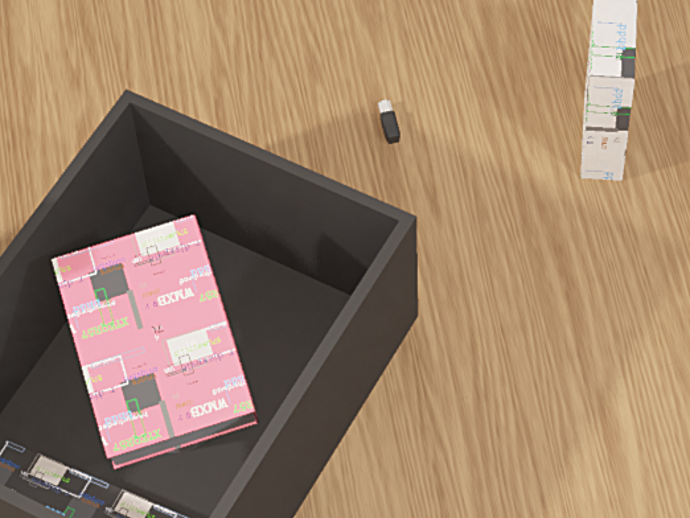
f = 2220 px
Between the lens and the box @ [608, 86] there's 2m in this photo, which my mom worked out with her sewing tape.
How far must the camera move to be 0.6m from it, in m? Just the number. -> 1.4
